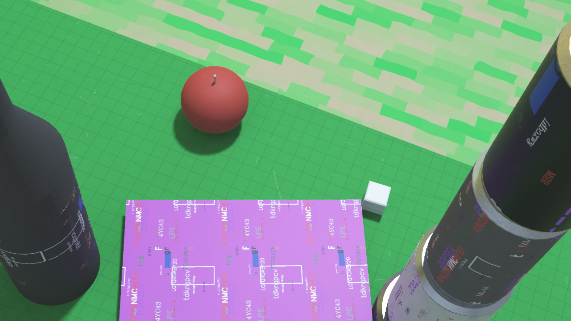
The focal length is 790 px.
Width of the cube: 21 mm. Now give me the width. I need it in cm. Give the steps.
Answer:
Real size = 2.1 cm, as given
So the width is 2.1 cm.
